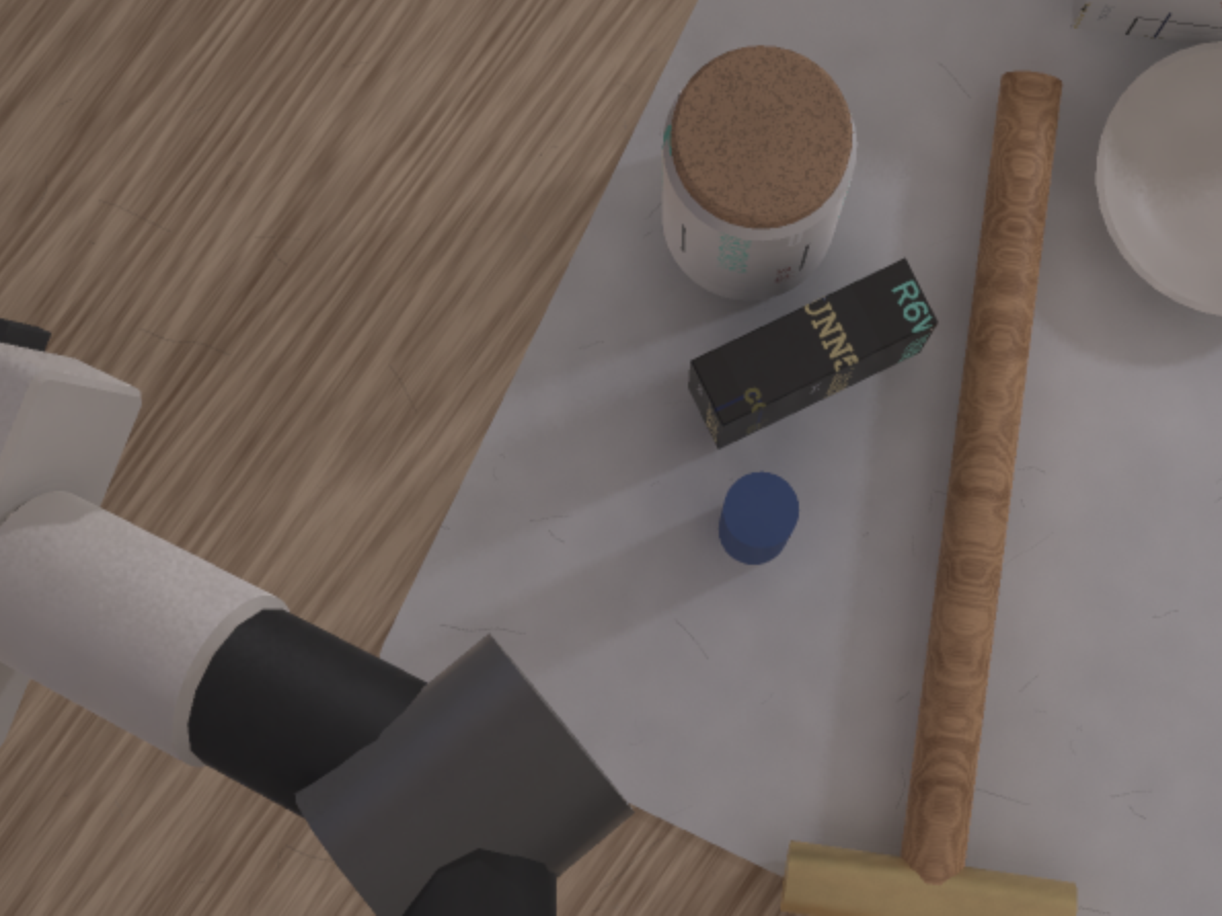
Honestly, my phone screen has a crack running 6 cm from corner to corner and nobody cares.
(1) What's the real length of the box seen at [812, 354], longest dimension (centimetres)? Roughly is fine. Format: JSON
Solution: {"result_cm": 9}
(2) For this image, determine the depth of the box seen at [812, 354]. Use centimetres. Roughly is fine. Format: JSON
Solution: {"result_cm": 101}
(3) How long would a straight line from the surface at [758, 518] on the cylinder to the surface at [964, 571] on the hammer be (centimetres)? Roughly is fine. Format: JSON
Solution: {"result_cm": 10}
